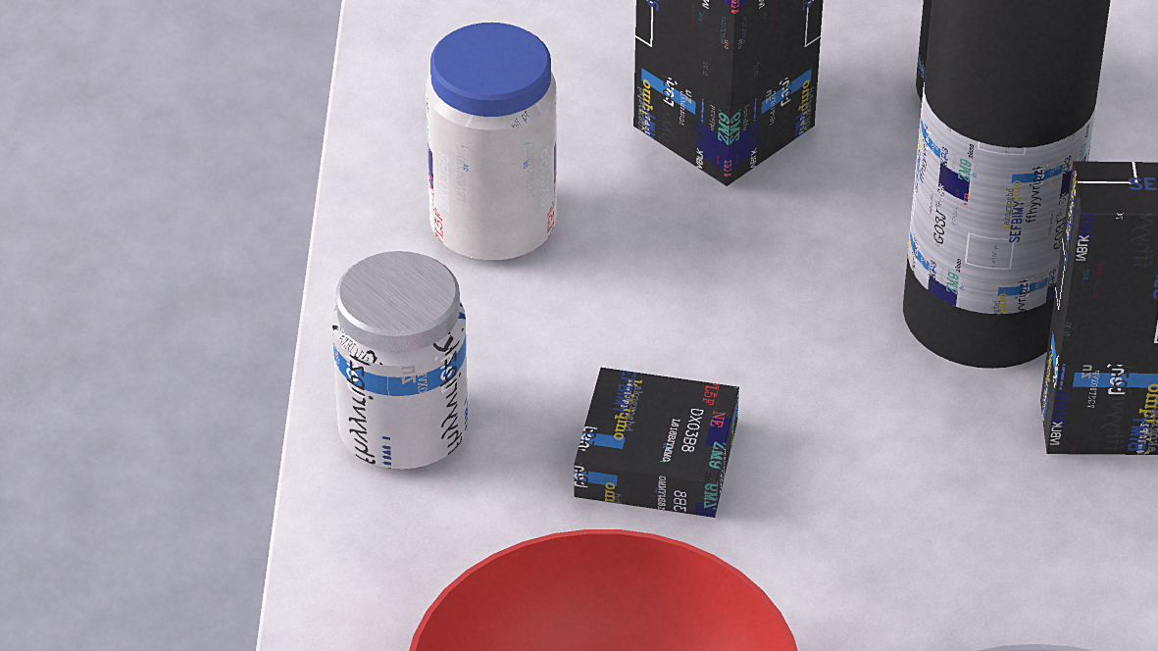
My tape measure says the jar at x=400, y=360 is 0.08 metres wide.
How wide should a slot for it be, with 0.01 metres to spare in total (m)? 0.09 metres
